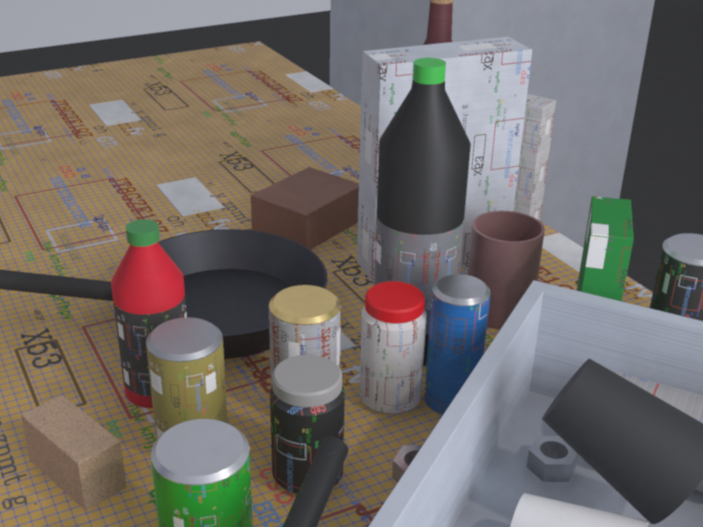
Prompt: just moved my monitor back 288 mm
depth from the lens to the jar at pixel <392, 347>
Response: 879 mm.

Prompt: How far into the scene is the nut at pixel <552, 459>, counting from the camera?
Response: 836 mm.

